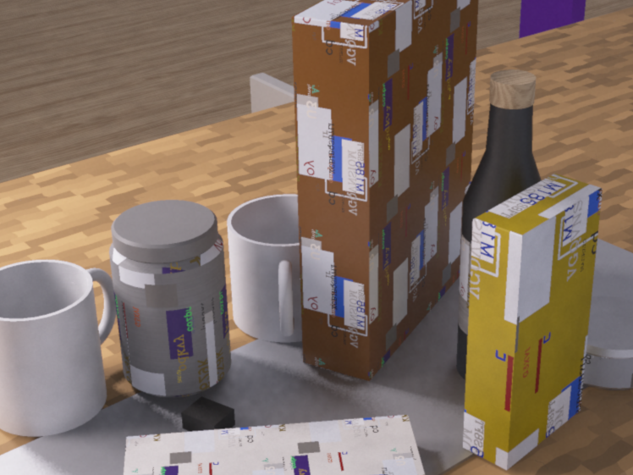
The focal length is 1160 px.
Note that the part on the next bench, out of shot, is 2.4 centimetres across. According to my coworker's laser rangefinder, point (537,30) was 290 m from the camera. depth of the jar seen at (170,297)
80.5 centimetres
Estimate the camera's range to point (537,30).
290 m can't be right. It looks like about 294.4 centimetres.
